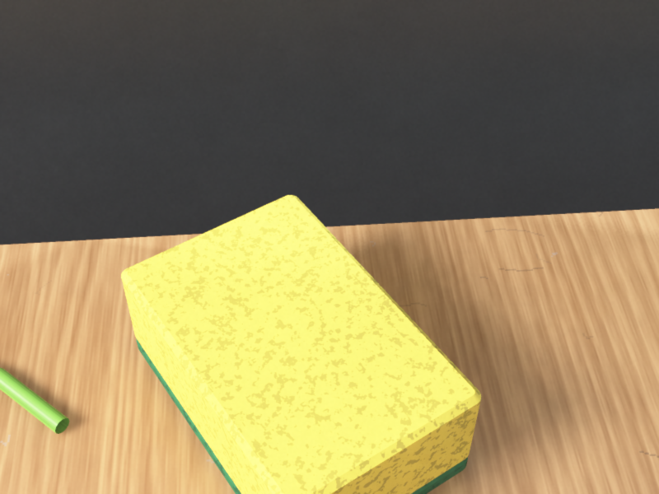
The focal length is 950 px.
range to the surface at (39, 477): 29.6 cm
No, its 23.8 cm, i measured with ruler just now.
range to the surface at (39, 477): 23.8 cm
